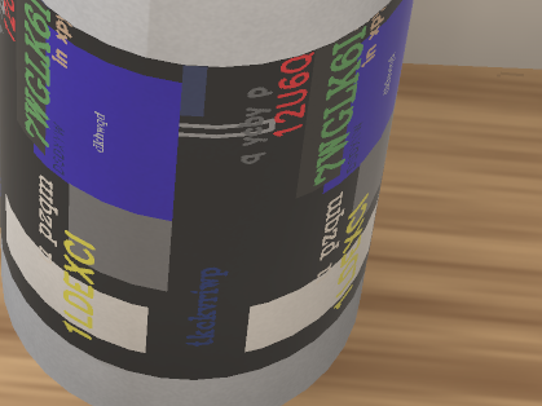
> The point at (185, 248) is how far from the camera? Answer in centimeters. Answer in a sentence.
The point at (185, 248) has a depth from the camera of 39.5 centimetres.
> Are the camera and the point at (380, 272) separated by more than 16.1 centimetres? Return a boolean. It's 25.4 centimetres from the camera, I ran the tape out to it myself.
True
